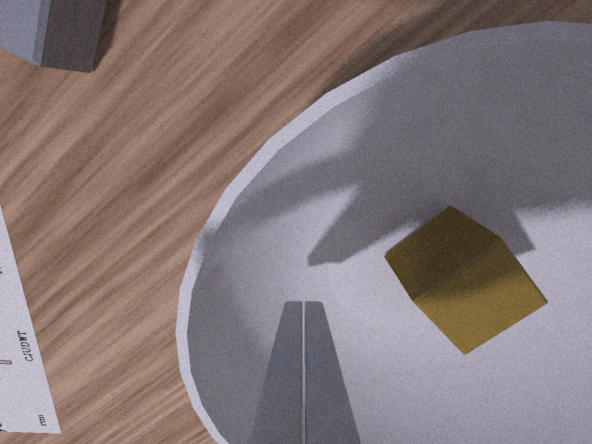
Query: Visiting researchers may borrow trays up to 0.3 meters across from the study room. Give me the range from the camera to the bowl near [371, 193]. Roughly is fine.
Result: 0.12 meters
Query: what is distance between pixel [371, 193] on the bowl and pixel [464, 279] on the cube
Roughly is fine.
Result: 0.05 meters
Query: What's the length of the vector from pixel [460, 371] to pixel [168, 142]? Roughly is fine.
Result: 0.17 meters
